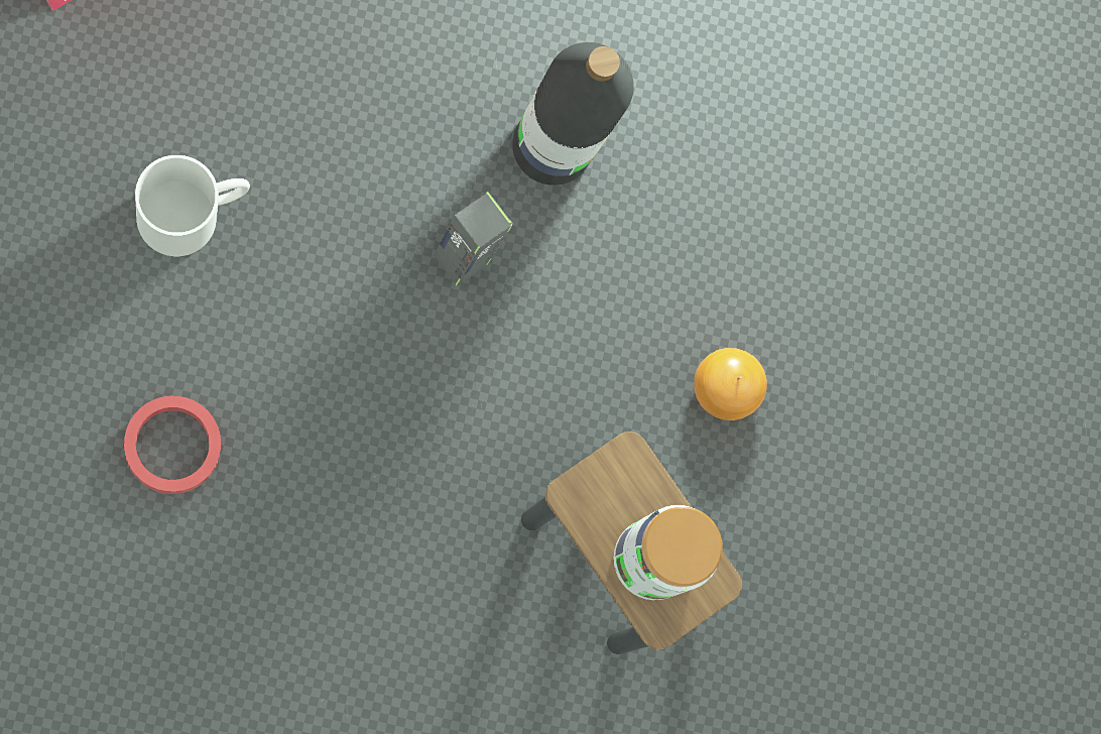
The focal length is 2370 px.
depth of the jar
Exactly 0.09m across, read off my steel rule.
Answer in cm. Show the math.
True span ≈ 9.0 cm (given)
Edge pixels: (649, 515), (687, 591)
Span in the image = √((687 − 649)² + (591 − 515)²) = 85 px
Distance = focal length × true span / span in the image = 2370 × 9.0 / 85 = 250.9 cm
